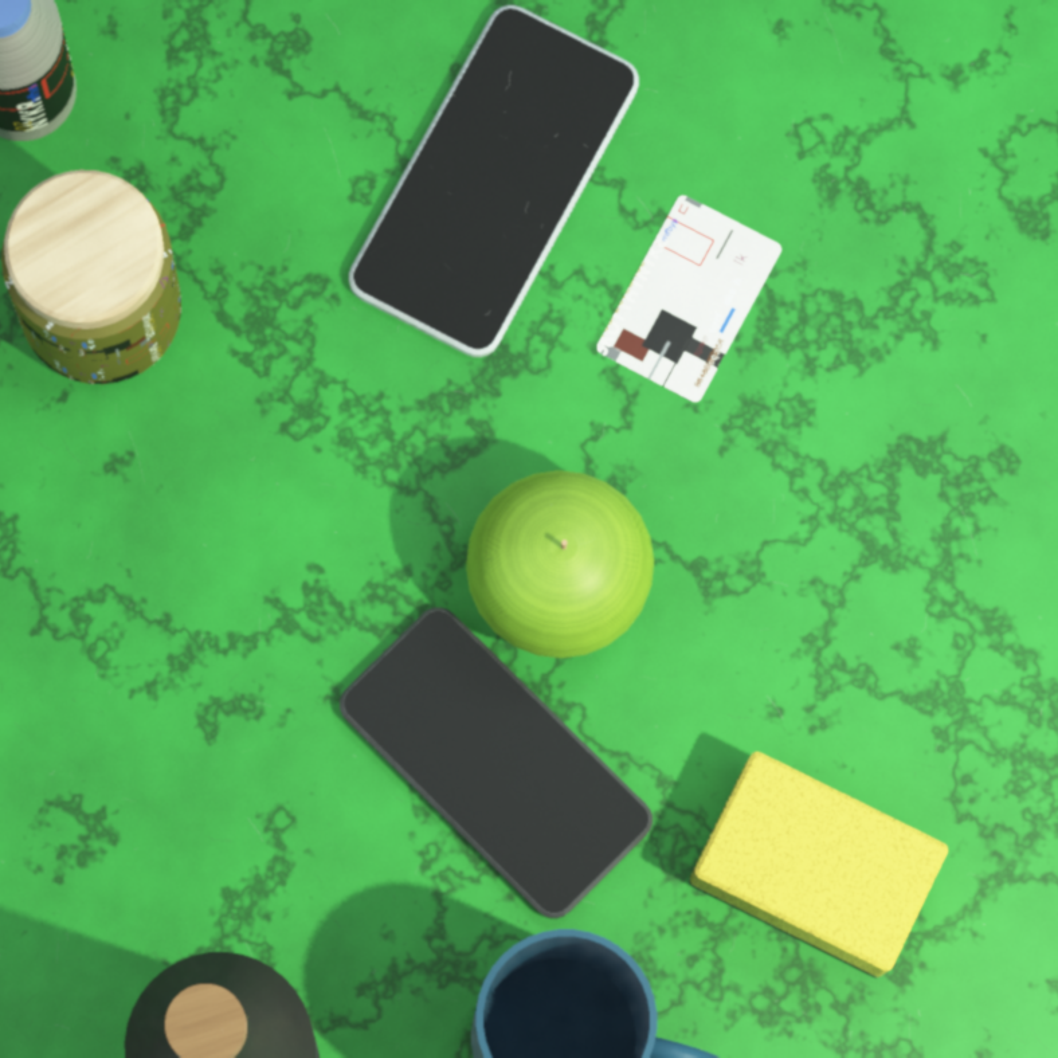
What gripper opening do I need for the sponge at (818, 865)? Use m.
0.07 meters.
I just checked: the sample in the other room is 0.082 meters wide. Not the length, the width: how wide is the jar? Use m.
0.07 meters.
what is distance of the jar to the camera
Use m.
1.71 meters.
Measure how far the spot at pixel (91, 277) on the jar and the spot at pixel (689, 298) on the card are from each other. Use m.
0.29 meters.
